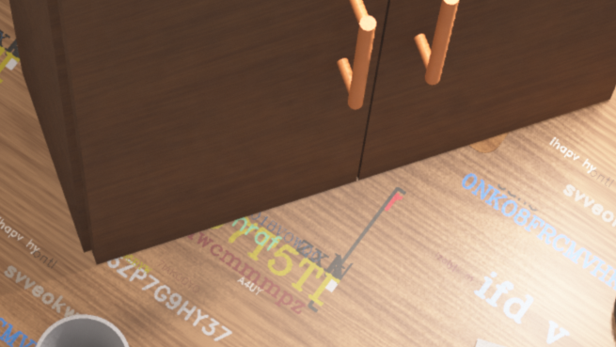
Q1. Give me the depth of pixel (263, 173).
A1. Pixel (263, 173) sits about 1.95 meters away.

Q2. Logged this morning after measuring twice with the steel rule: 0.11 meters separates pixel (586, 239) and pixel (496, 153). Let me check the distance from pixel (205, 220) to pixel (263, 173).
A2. Straight line: 0.09 meters.

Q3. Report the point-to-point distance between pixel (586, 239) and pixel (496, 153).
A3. It's 0.11 meters, as stated.

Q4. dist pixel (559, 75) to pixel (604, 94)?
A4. 0.1 meters

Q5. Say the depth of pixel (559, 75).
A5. 2.07 meters.

